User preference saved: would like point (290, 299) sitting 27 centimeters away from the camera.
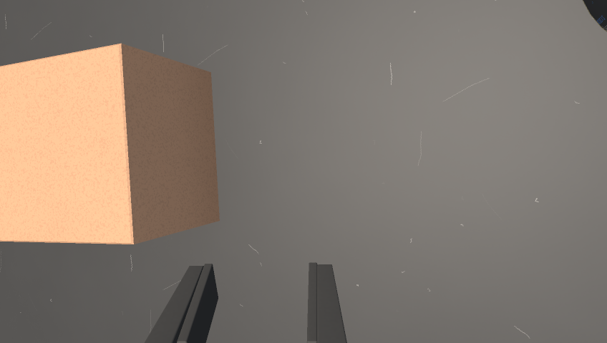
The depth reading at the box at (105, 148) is 20 centimeters.
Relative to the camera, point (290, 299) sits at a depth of 25 centimeters.
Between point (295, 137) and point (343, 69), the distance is 5 centimeters.
